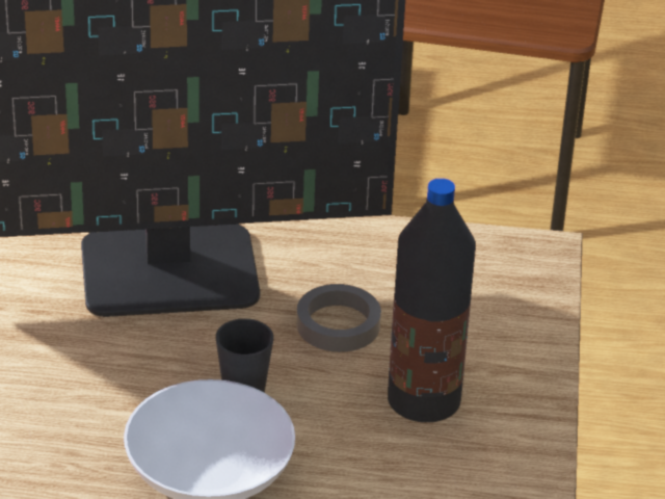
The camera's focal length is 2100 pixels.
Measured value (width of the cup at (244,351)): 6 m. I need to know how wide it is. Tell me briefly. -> Roughly 6 centimeters. The 6 m figure must have the wrong number or unit.
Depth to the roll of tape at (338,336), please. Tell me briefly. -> Roughly 255 centimeters from the viewpoint.
